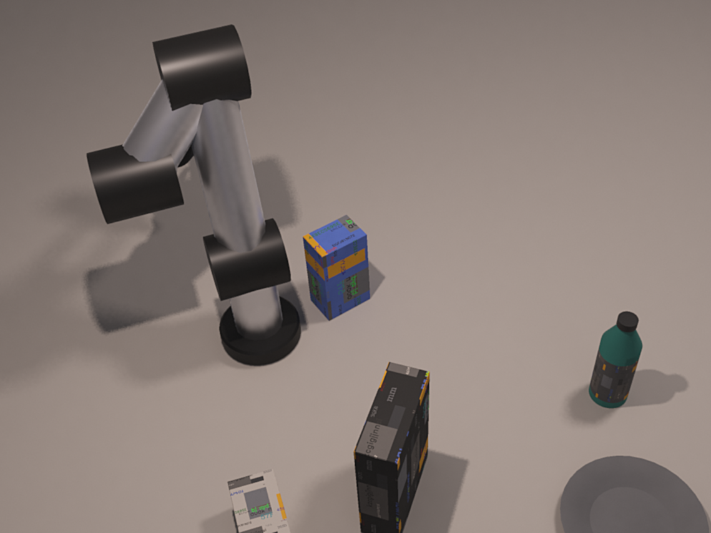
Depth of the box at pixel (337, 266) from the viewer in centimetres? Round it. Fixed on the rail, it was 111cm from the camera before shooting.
111cm
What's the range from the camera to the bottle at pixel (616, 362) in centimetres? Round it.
99cm
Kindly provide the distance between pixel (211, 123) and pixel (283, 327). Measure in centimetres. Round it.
31cm
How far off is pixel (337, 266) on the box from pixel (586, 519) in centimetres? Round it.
42cm
